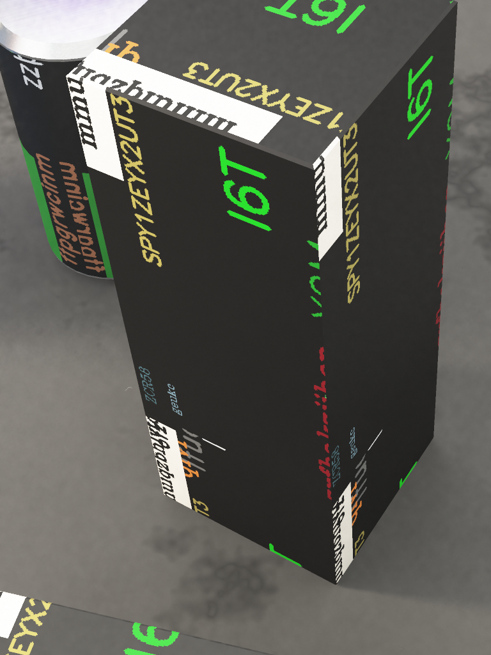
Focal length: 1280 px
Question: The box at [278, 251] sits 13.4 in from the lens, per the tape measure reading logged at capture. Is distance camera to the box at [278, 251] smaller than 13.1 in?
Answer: no

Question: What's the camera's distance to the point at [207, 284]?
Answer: roughly 14.6 in

